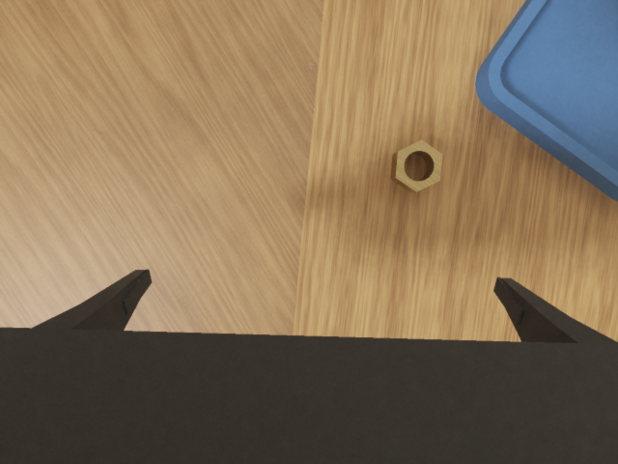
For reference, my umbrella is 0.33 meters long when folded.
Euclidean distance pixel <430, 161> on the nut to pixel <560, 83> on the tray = 0.07 meters
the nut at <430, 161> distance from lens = 0.16 meters
